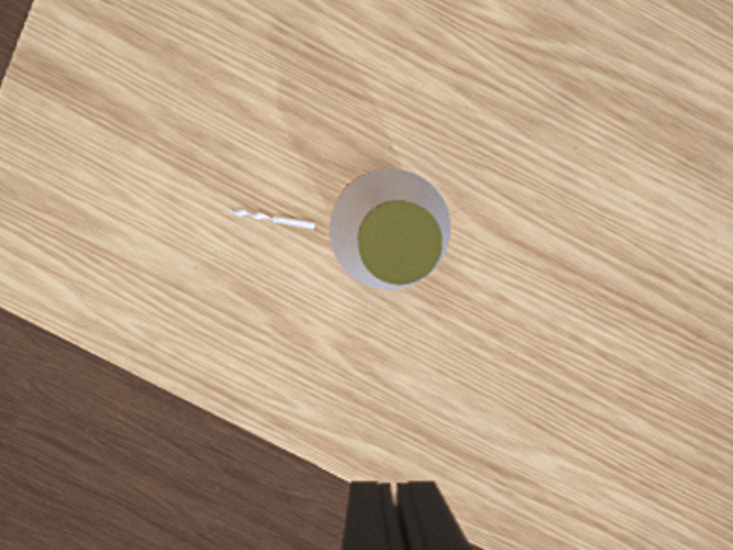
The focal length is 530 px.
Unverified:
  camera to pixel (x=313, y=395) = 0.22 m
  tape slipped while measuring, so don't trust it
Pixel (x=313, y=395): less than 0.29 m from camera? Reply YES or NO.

NO

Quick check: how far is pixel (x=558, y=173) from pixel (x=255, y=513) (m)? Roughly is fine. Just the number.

1.16

